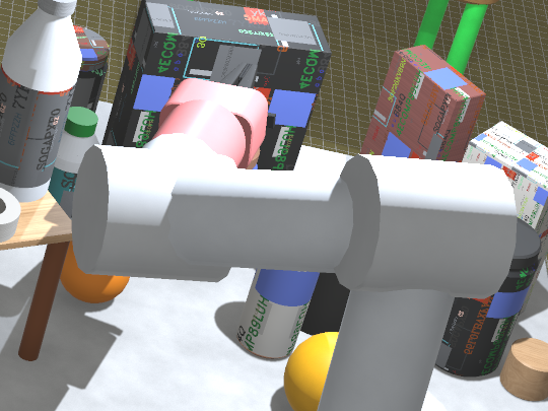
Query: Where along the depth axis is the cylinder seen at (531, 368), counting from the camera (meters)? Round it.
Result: 2.4
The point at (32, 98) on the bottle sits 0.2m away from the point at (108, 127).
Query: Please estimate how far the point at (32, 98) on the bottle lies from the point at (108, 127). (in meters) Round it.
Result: 0.2
